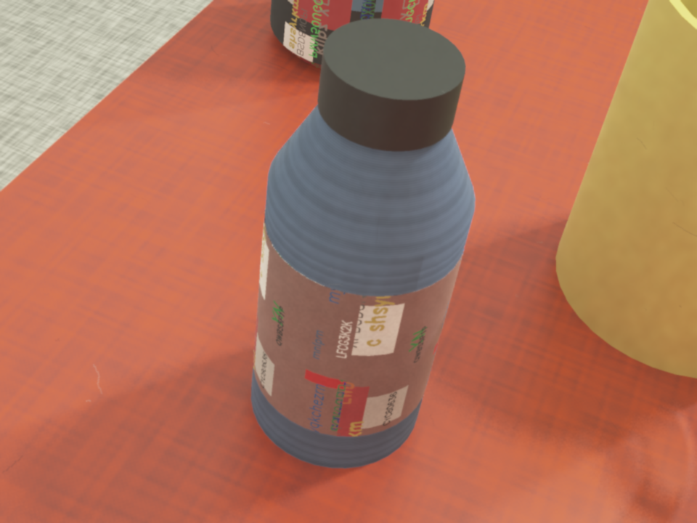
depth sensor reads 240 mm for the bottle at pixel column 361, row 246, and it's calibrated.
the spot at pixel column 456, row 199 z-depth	248 mm.
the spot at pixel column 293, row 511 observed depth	292 mm.
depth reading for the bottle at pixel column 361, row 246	240 mm.
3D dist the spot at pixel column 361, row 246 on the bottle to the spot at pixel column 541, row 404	122 mm.
